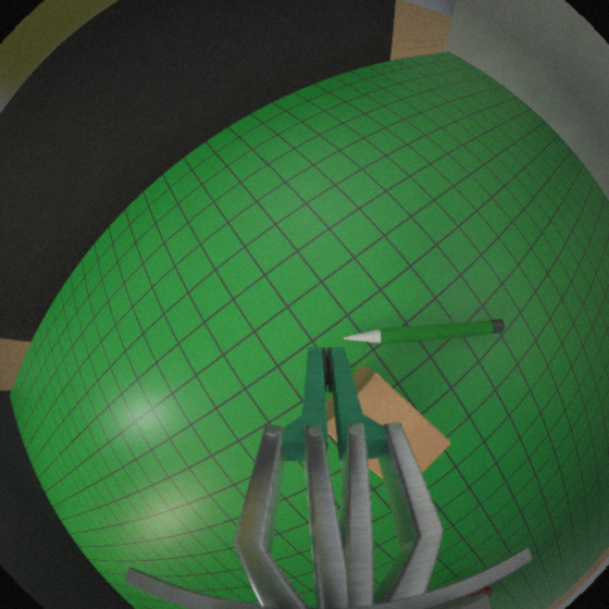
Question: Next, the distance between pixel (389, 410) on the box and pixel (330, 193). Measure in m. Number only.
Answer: 0.185

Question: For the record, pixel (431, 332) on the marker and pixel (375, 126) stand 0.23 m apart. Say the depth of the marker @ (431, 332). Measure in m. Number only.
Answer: 0.172

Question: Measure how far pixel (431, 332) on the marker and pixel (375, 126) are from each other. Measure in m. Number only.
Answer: 0.23

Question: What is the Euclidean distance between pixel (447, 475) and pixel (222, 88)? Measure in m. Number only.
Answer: 0.627

